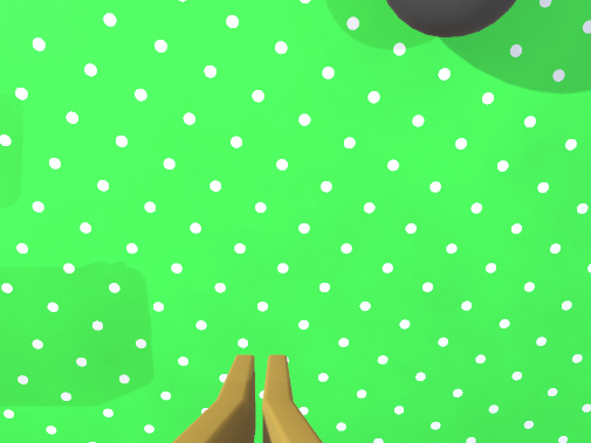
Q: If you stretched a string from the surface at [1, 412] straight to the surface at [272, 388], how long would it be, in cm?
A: 24 cm.
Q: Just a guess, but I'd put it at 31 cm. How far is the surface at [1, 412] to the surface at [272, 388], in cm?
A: 24 cm.
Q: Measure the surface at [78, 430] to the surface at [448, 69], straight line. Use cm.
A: 26 cm.
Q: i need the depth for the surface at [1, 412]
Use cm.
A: 29 cm.
